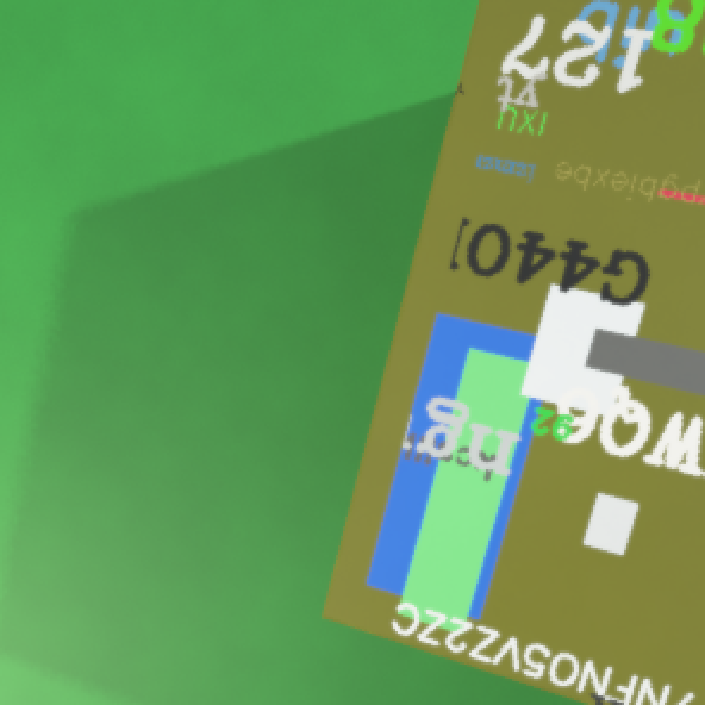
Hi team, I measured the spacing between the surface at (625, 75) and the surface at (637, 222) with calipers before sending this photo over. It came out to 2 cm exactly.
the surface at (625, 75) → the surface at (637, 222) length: 2 cm
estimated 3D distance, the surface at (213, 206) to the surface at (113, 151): 3 cm
